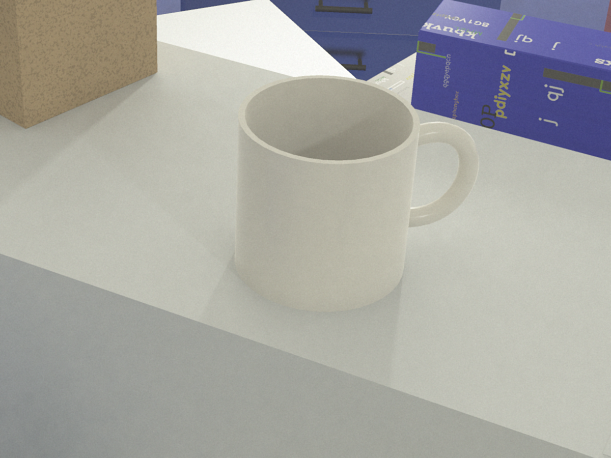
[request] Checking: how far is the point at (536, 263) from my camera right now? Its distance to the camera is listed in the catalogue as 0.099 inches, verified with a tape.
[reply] Roughly 25.5 inches. The 0.099 inches figure must have the wrong number or unit.
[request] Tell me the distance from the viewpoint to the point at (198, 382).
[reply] Depth: 24.2 inches.
